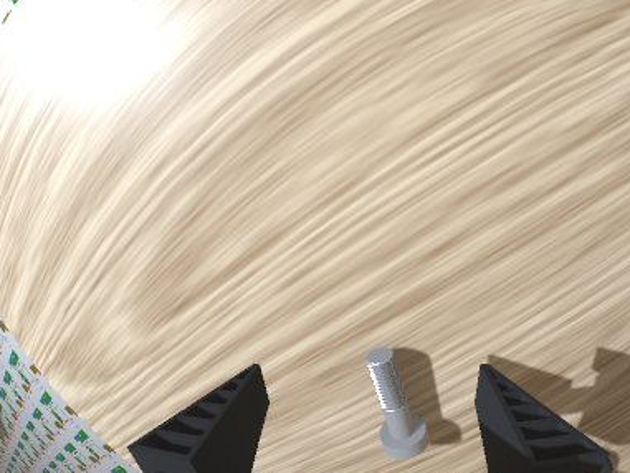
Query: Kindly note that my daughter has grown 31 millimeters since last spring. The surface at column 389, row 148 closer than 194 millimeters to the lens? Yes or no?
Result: Yes.
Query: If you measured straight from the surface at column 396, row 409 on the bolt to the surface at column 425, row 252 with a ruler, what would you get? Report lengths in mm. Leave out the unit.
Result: 91
